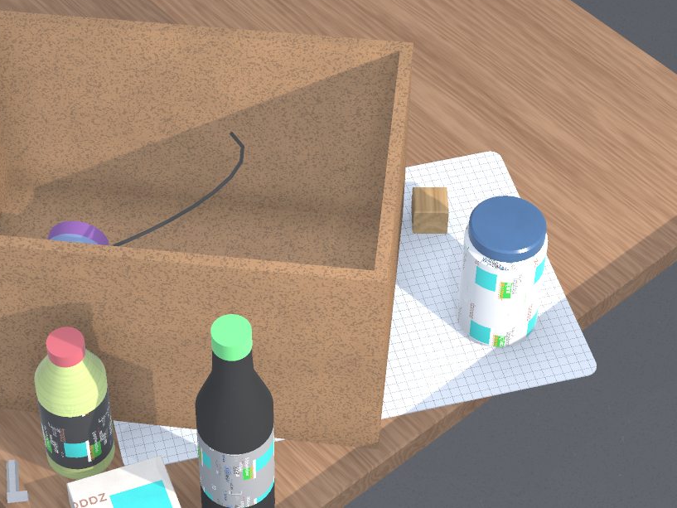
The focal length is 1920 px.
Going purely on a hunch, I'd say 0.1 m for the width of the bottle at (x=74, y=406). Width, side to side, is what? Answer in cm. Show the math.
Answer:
Depth ≈ 153.4 cm
Edge pixels: (39, 407), (108, 398)
Size in pixels = √((108 − 39)² + (407 − 398)²) = 70 px
Physical size = depth × size in pixels ÷ focal length = 153.4 × 70 ÷ 1920 = 5.6 cm
